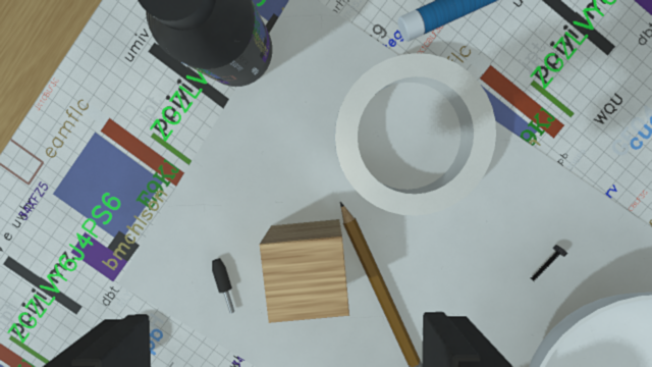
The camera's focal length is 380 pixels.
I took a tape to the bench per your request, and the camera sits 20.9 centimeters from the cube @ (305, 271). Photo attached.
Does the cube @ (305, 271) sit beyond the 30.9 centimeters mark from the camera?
No.

